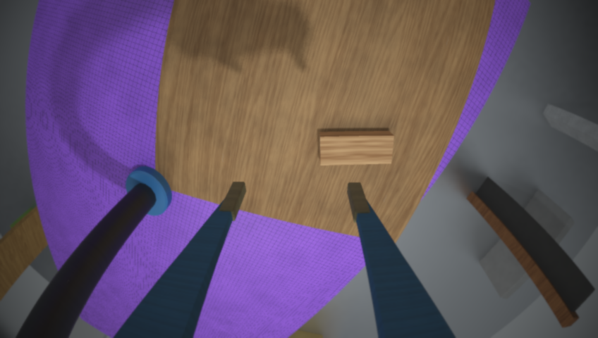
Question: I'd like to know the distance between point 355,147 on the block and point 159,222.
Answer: 37.9 cm.

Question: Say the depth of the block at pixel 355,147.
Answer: 31.8 cm.

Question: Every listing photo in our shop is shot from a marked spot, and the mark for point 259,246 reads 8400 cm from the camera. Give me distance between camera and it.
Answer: 8400 cm can't be right. It looks like about 42.8 cm.

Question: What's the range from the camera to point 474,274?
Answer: 177.7 cm.

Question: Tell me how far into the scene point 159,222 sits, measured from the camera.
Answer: 41.6 cm.

